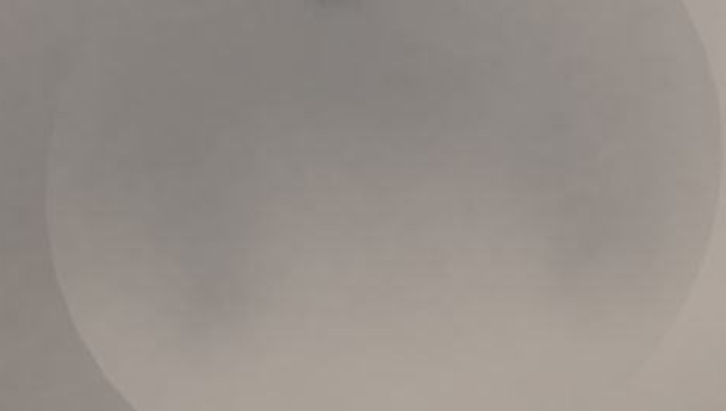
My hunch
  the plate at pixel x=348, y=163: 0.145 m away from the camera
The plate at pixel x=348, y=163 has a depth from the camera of 0.186 m.
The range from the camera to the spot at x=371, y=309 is 0.199 m.
